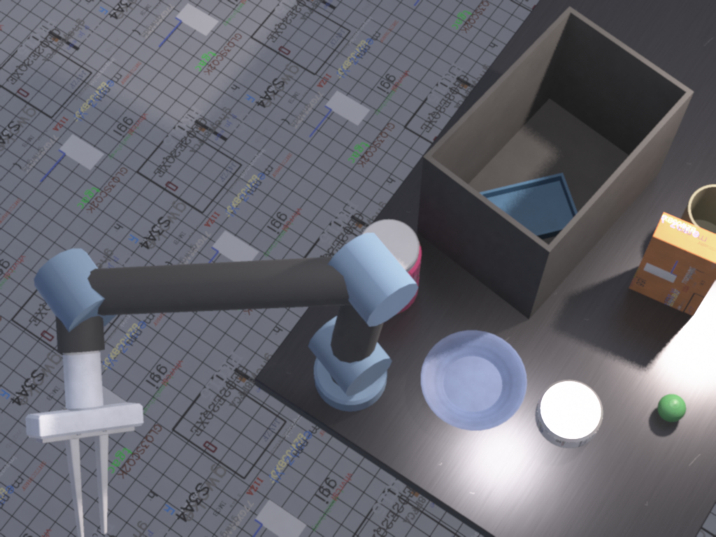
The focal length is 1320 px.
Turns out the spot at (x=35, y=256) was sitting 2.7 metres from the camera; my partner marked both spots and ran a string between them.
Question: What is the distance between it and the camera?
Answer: 2.7 metres

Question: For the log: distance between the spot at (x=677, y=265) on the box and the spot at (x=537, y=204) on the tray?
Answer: Roughly 0.25 metres

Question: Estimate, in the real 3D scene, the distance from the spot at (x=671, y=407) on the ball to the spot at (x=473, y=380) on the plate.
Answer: Roughly 0.27 metres

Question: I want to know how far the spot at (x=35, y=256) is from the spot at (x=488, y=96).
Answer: Roughly 1.28 metres

